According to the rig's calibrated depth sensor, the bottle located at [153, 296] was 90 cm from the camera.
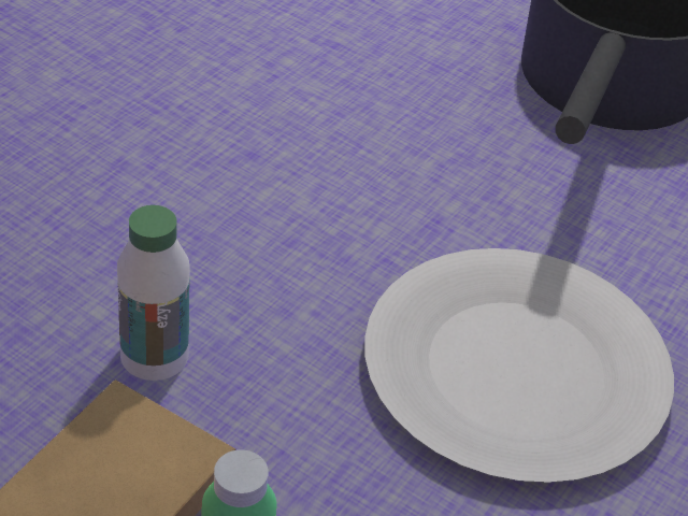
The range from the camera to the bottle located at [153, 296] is 90 cm.
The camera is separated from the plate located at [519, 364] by 99 cm.
